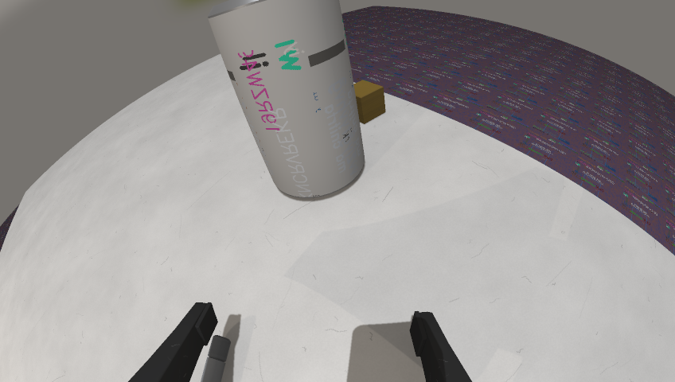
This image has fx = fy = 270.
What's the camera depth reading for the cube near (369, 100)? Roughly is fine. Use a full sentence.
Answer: The camera sees the cube near (369, 100) at a depth of 21 centimetres.
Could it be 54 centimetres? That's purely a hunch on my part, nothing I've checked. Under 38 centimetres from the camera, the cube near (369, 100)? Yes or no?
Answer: yes
